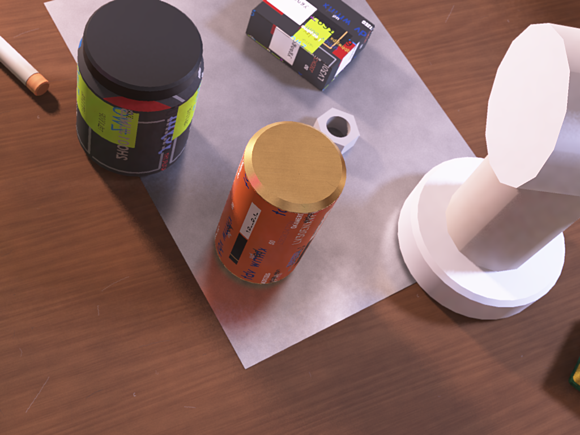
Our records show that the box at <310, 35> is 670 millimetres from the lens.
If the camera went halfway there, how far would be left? It works out to 335 millimetres.
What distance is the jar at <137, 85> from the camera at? Relative to the camera, the jar at <137, 85> sits at a depth of 510 millimetres.
